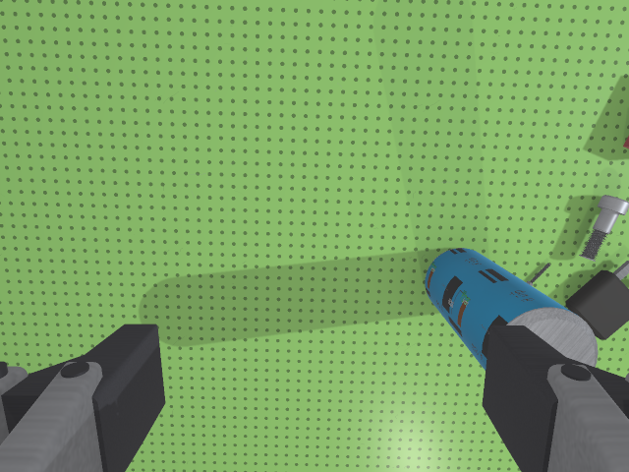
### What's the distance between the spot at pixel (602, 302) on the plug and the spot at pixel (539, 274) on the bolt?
5 cm

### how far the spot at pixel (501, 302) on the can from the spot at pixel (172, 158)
24.3 cm

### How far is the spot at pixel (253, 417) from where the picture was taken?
36.4 cm

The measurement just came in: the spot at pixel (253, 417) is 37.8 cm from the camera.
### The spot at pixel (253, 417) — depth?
37.8 cm

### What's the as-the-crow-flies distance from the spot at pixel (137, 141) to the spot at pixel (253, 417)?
25.1 cm

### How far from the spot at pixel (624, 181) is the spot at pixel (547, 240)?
7.3 cm

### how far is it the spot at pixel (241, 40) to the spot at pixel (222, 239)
15 cm

